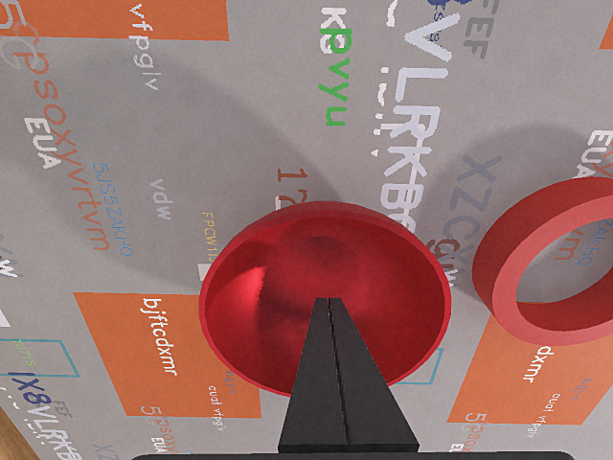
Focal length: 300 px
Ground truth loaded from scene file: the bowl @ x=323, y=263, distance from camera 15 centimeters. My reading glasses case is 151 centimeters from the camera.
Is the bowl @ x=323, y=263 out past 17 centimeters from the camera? no
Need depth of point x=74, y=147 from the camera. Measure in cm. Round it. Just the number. 13
